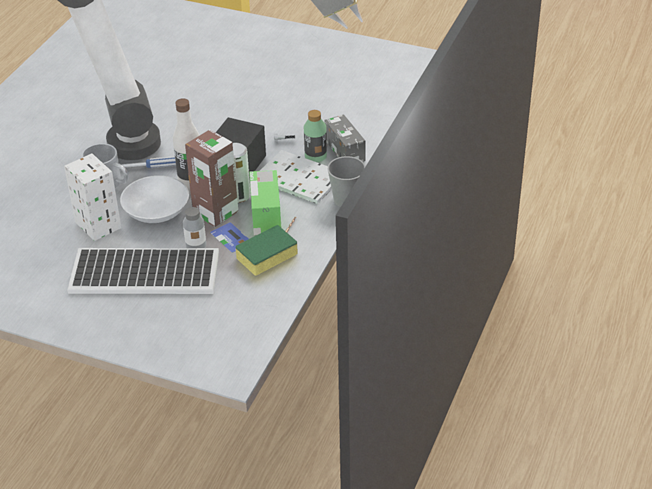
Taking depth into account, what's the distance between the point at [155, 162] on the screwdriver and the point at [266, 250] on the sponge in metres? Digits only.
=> 0.43
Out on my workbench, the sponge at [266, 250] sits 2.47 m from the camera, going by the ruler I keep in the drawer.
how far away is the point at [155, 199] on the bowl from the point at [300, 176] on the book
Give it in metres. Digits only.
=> 0.31
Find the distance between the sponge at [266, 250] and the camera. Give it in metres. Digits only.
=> 2.47
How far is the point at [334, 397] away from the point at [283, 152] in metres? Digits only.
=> 0.66
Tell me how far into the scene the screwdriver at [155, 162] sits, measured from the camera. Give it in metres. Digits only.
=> 2.72
